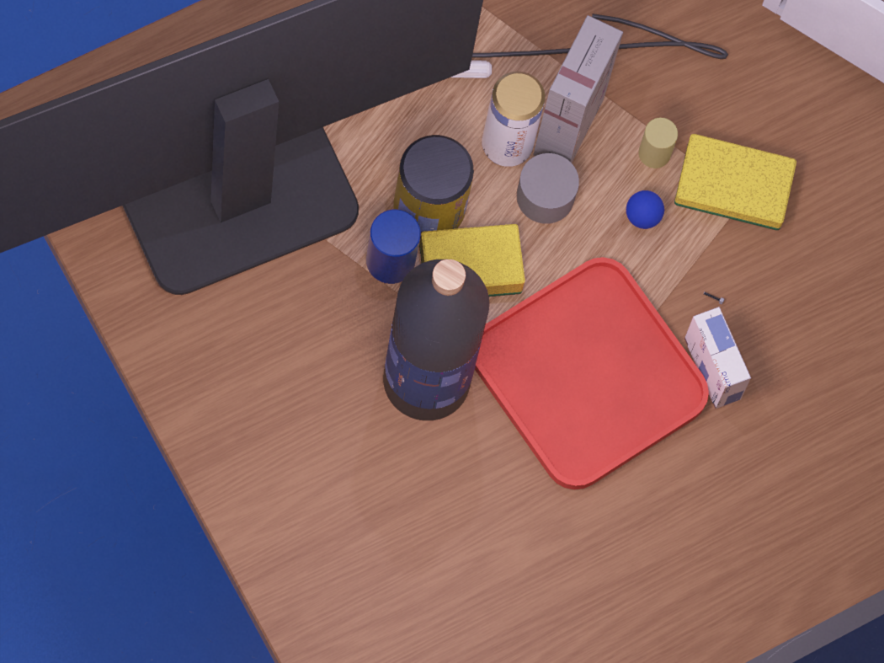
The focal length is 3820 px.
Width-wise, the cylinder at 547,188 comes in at 6 centimetres.
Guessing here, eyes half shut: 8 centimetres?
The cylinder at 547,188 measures 6 centimetres across.
